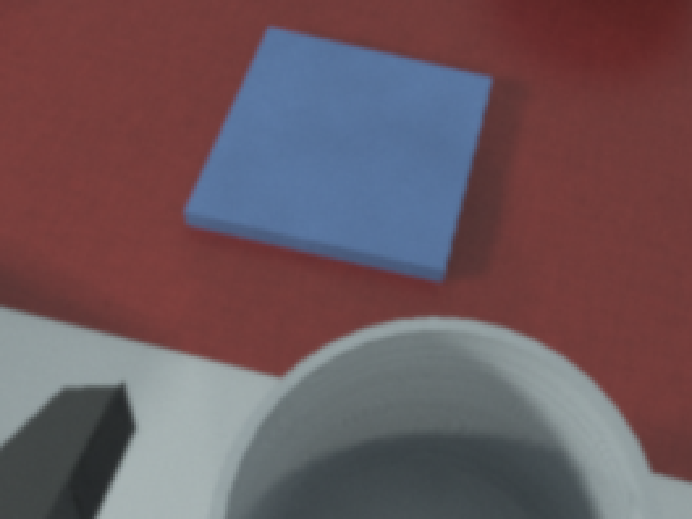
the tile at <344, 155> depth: 34.2cm
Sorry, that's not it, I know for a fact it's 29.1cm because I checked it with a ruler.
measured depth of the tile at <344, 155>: 29.1cm
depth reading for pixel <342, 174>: 28.8cm
